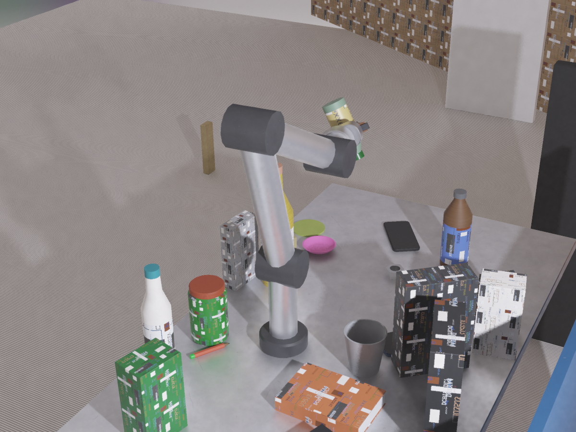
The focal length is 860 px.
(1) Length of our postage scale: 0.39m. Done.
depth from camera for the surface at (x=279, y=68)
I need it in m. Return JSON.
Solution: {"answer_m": 5.8}
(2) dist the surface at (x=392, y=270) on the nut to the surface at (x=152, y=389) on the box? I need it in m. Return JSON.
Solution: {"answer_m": 0.8}
